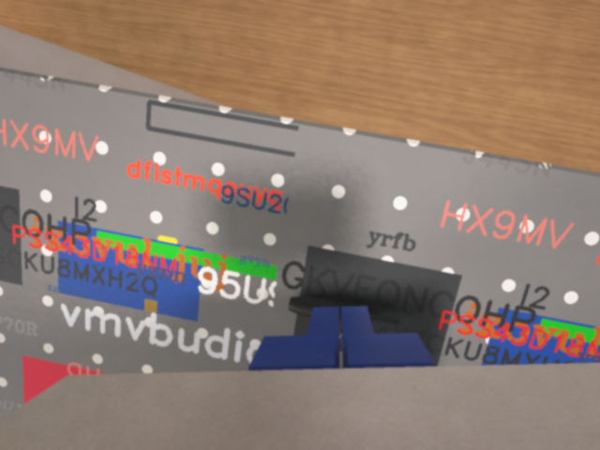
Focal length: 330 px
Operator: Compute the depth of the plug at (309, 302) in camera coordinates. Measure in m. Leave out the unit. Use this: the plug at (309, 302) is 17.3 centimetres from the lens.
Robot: 0.173
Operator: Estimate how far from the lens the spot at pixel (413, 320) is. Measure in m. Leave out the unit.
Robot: 0.173
